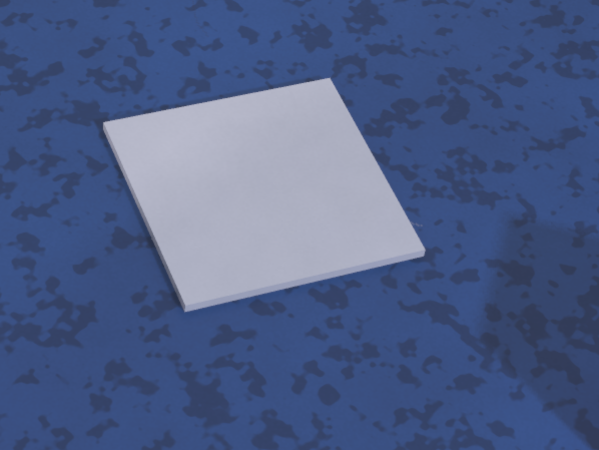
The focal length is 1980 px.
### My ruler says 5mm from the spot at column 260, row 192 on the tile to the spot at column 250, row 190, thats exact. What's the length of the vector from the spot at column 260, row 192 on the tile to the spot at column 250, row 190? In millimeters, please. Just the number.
5

